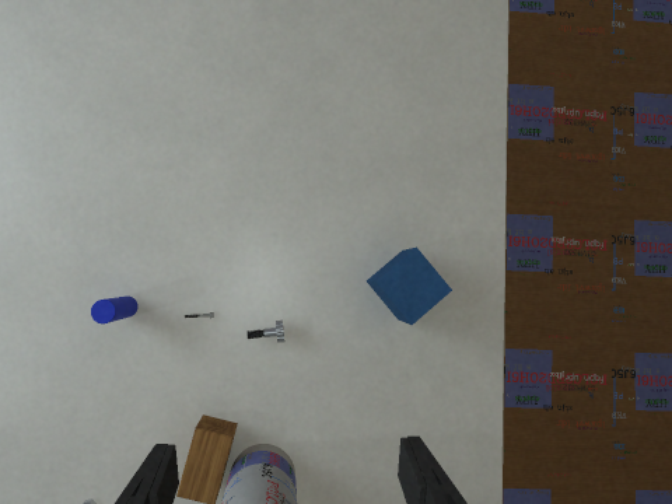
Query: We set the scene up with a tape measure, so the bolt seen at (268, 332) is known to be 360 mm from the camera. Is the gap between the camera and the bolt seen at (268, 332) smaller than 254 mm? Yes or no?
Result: no
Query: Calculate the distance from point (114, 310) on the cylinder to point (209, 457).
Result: 142 mm
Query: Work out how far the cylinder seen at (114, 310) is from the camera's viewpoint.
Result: 311 mm
